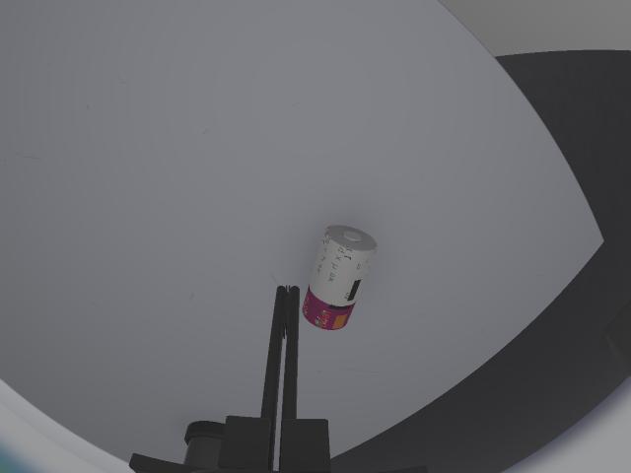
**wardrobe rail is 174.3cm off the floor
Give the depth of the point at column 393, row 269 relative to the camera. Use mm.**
about 211 mm

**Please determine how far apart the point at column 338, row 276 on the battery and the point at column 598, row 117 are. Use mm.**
about 1561 mm

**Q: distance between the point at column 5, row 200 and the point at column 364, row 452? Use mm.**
about 2587 mm

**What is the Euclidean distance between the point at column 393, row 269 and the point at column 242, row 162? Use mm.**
about 126 mm

